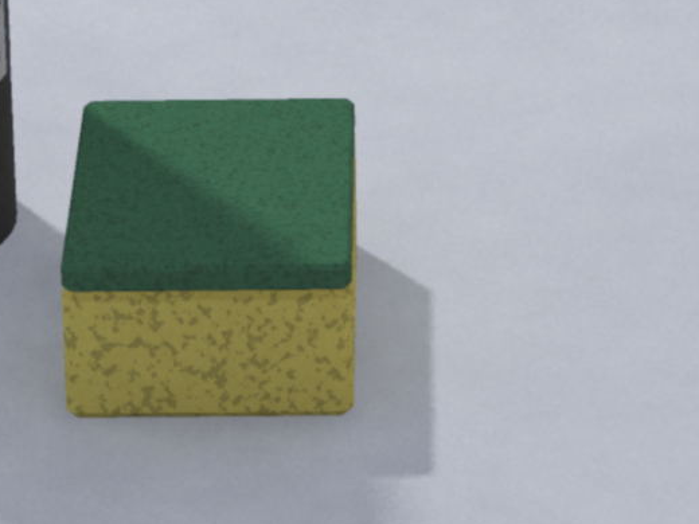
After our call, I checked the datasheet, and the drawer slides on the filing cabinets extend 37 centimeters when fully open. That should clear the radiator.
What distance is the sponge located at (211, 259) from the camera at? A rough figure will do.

117 centimeters from the camera.

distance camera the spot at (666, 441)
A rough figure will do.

It's about 117 centimeters away.

